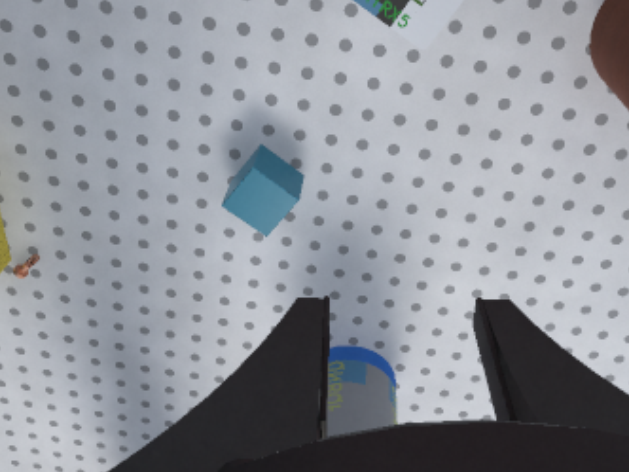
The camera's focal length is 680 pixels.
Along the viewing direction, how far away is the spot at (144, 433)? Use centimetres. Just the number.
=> 54.1
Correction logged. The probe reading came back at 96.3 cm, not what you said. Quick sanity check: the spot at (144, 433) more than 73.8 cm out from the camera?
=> Yes.
